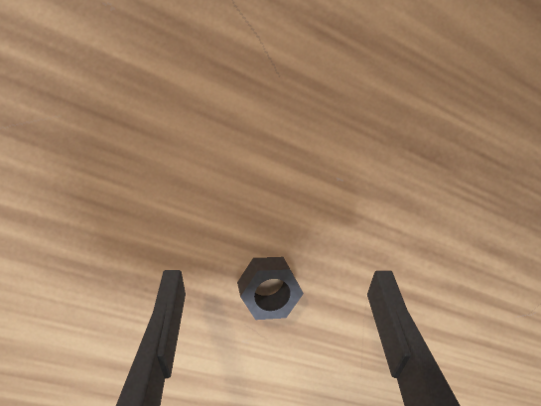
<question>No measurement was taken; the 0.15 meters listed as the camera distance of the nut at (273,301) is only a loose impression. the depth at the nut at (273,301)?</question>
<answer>roughly 0.17 meters</answer>
